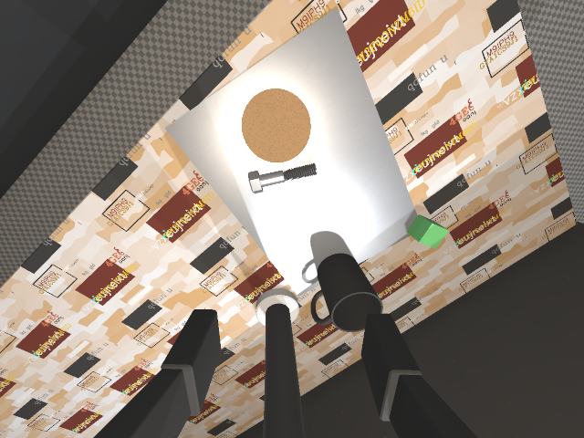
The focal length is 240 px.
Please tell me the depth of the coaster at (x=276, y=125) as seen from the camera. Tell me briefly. 35.3 centimetres or so.
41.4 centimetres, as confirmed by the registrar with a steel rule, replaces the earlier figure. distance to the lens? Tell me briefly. Depth: 41.4 centimetres.
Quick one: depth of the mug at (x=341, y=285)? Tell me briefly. Depth: 45.5 centimetres.
